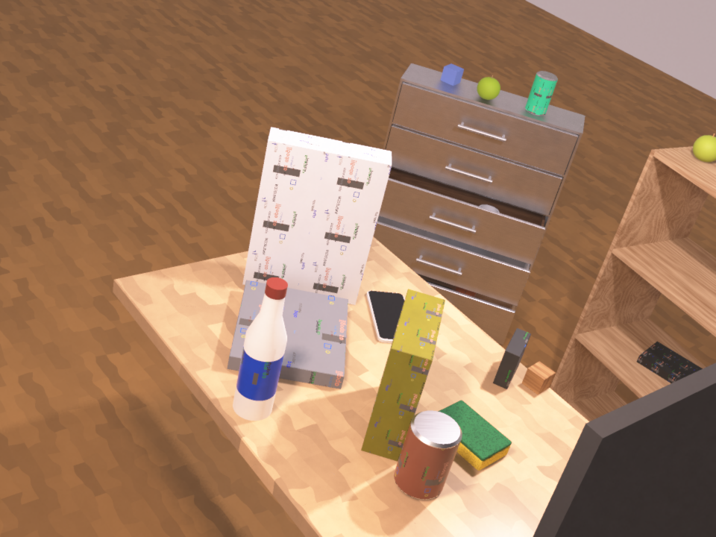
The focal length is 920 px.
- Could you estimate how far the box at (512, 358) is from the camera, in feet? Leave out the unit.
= 5
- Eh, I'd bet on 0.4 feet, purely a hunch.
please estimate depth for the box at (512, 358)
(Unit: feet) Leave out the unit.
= 5
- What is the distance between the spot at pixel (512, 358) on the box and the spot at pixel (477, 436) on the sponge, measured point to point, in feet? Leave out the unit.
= 0.6
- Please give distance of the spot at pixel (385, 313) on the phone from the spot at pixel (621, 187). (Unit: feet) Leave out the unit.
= 9.7
